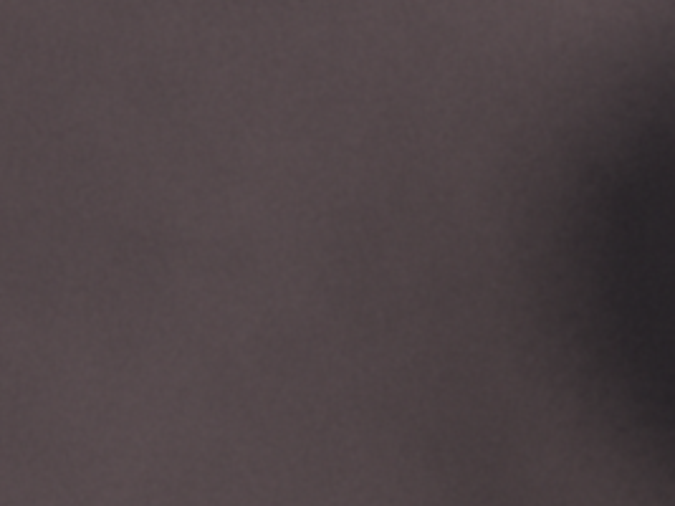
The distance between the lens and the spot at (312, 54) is 77 centimeters.
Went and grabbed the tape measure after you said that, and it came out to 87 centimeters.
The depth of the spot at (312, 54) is 87 centimeters.
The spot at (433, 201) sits 87 centimeters from the camera.
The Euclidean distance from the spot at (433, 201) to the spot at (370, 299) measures 2 centimeters.
